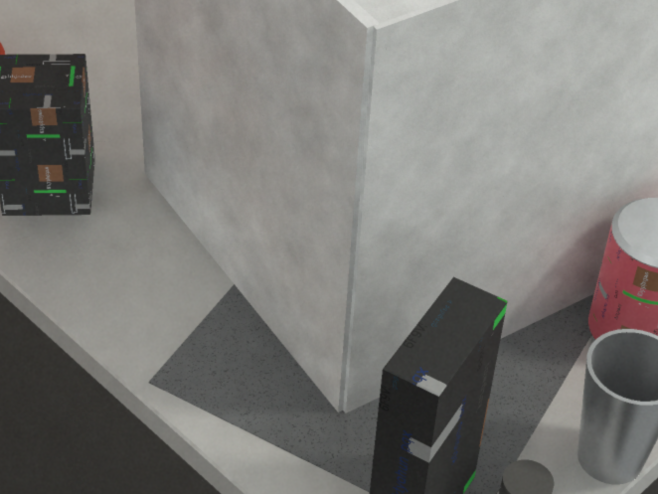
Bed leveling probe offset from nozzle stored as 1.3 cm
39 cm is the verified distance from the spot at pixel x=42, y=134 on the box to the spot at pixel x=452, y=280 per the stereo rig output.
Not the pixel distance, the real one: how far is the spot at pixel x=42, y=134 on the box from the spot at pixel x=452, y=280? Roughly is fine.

39 cm

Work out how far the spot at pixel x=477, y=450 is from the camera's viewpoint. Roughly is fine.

98 cm

